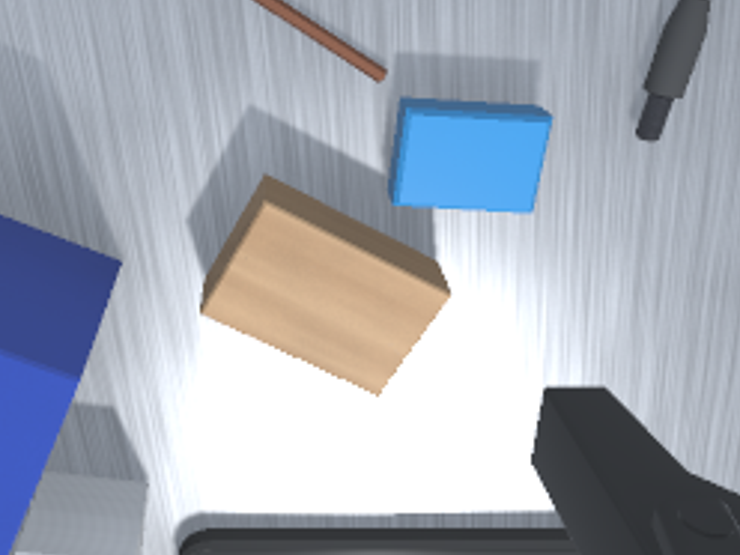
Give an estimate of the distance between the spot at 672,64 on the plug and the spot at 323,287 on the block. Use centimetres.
9 cm
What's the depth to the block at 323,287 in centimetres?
19.1 cm
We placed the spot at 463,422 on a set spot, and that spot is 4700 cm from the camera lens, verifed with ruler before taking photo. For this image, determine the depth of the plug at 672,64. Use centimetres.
18.8 cm
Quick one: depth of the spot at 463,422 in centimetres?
I think there's been a mix-up: it looks like 23.7 cm, not 4700 cm.
